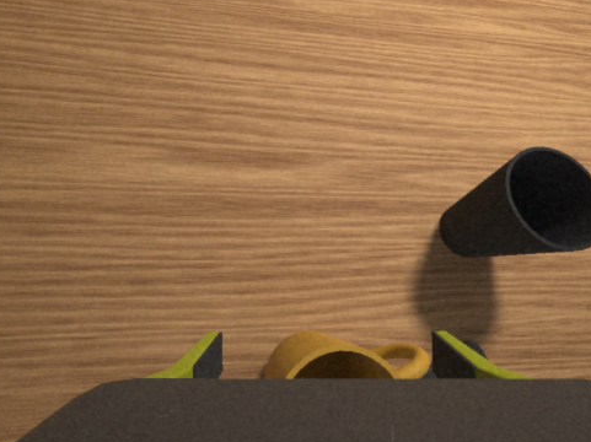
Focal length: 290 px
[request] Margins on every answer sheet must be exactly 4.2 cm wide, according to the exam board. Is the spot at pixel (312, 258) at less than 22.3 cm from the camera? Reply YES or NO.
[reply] NO
